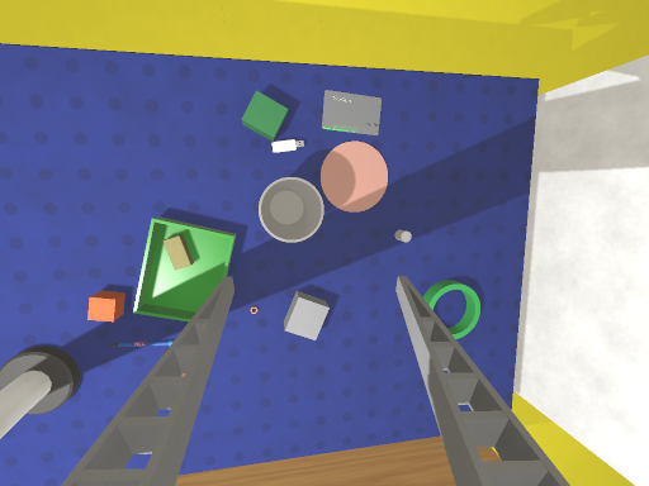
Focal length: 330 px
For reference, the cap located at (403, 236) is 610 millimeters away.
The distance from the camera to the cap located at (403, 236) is 610 millimeters.
